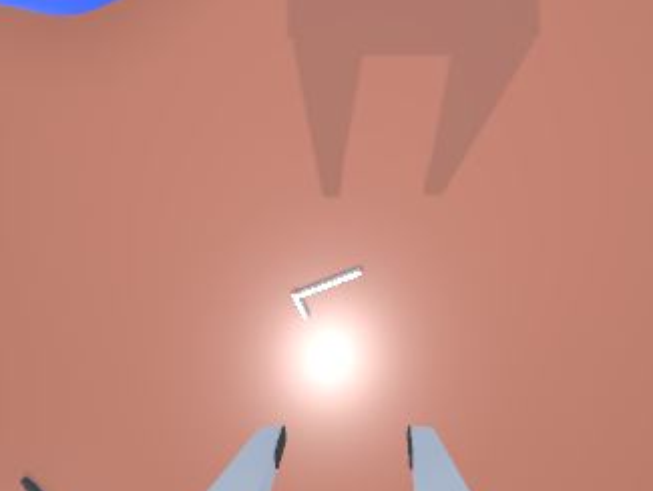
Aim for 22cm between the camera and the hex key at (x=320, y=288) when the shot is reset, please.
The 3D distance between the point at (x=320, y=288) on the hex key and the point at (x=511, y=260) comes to 8cm.
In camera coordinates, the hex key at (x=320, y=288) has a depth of 24cm.
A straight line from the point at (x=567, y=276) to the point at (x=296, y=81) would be 14cm long.
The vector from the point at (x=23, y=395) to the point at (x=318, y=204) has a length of 19cm.
